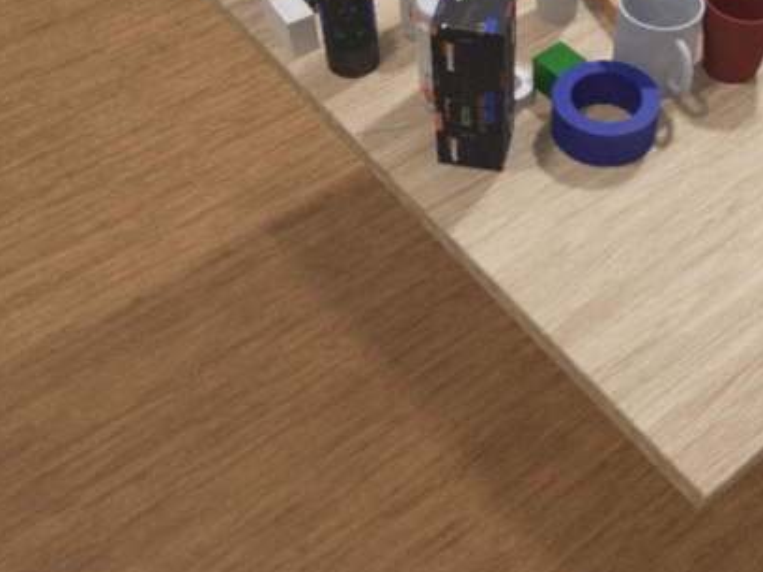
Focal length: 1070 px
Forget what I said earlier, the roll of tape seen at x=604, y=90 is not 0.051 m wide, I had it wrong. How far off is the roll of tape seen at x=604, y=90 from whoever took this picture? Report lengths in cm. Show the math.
Actual span ≈ 10.8 cm
Opposite edges: (553, 110), (657, 117)
Apparent span = √((657 - 553)² + (117 - 110)²) = 104 px
Depth = focal length × actual span / apparent span = 1070 × 10.8 / 104 = 111.1 cm
